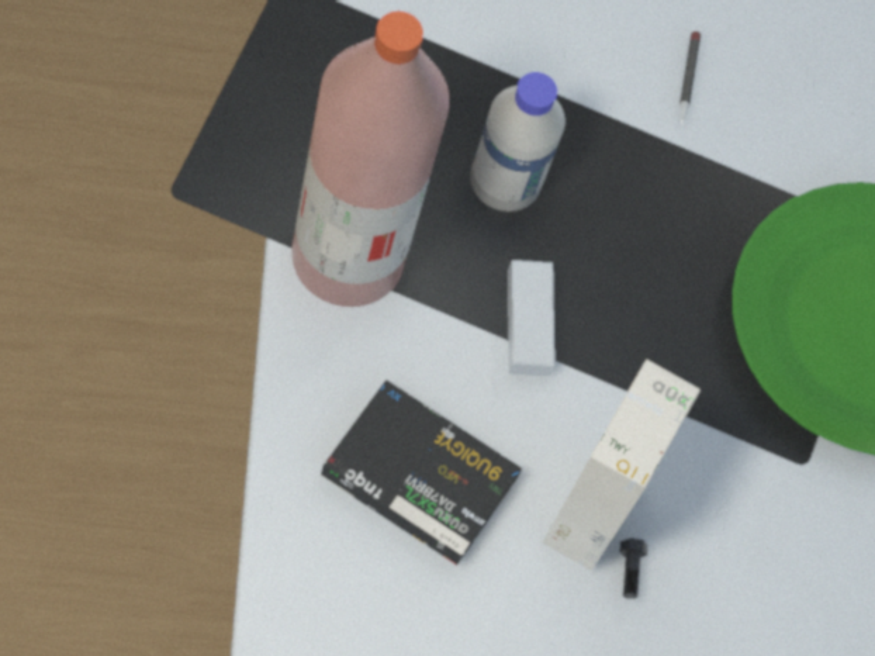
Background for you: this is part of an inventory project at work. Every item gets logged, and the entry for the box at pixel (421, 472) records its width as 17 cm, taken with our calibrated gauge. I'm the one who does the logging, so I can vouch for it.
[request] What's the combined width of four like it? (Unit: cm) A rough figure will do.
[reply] 68
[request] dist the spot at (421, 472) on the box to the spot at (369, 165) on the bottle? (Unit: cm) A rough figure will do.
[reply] 34
